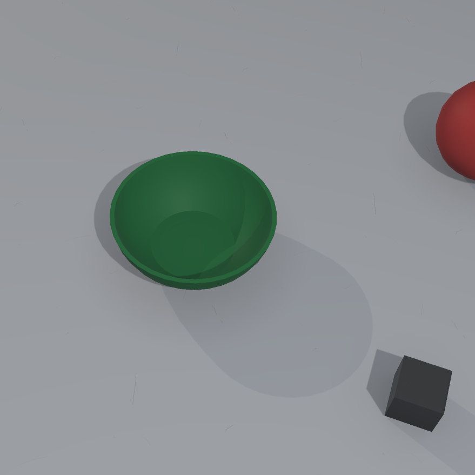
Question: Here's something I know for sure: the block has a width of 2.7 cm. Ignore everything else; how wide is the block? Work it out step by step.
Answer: True size ≈ 2.7 cm, as given
There's nothing to calculate: the width is 2.7 cm.
